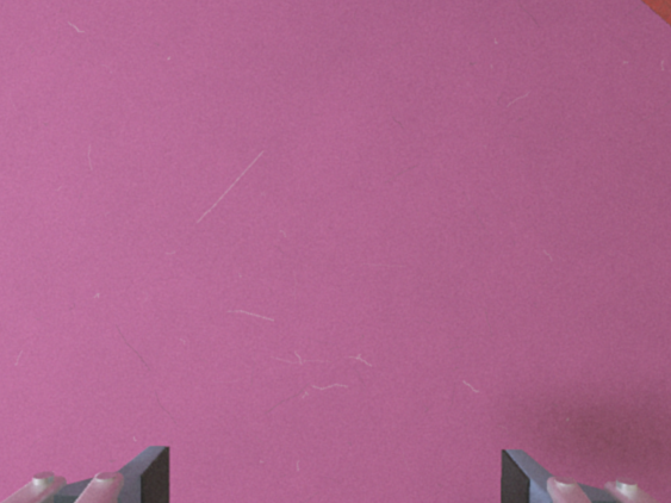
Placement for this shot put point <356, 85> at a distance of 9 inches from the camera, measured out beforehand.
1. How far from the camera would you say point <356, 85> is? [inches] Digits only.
9
